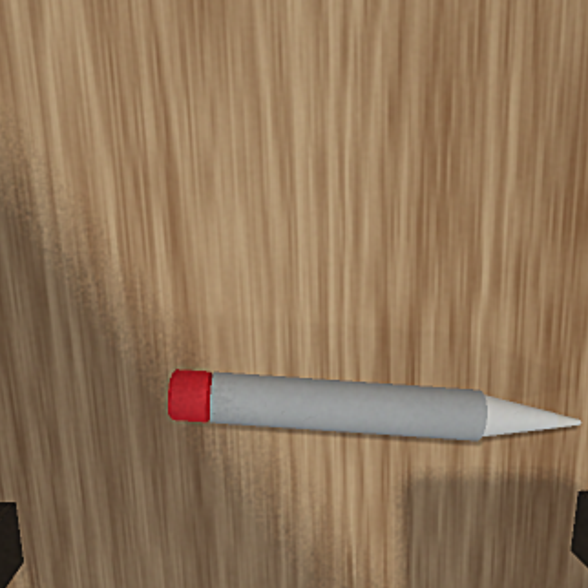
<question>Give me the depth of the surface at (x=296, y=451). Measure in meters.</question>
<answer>approximately 0.159 m</answer>
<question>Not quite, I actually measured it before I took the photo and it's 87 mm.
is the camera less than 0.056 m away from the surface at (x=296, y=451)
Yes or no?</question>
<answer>no</answer>
